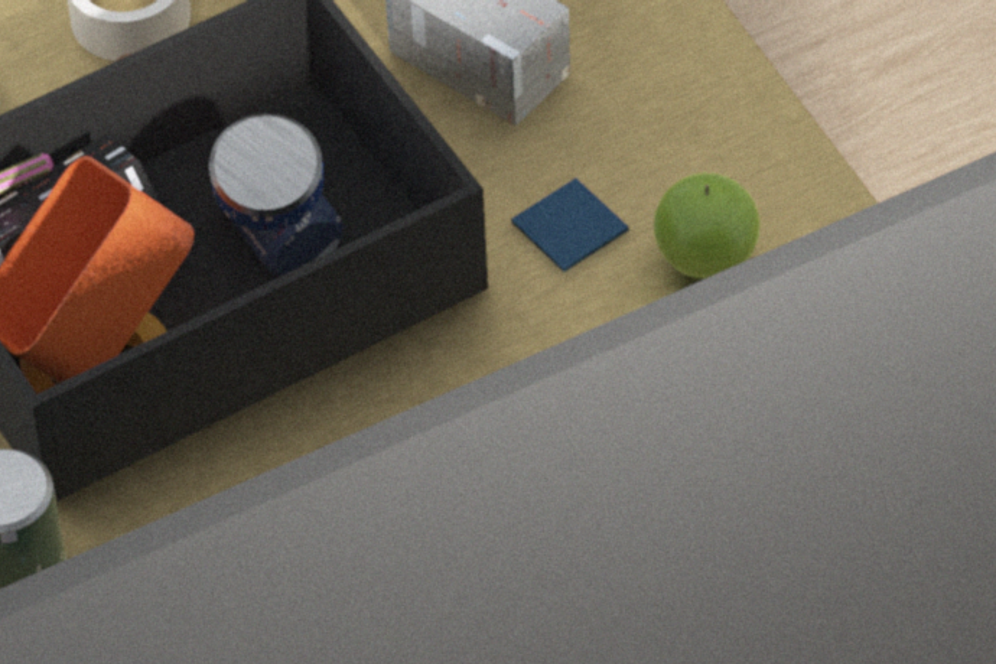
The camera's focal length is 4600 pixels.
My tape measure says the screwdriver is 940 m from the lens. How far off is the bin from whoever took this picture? 3.35 m.
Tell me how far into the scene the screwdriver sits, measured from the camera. About 3.48 m, going by the photo. Is 940 m a typo?
